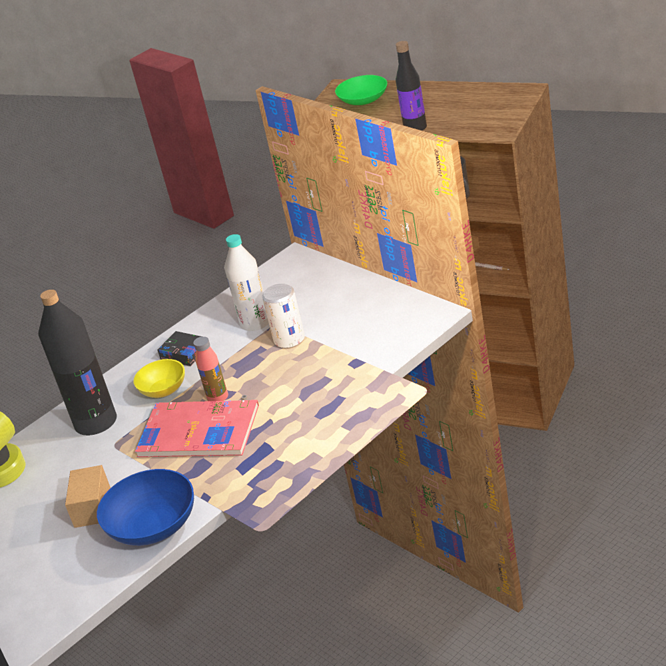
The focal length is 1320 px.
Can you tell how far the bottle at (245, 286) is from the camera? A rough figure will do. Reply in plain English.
Looks like 272cm.
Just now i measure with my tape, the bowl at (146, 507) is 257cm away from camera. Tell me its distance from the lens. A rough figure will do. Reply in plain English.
257cm, going by the figure you gave.
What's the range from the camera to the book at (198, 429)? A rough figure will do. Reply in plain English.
That's 272cm.
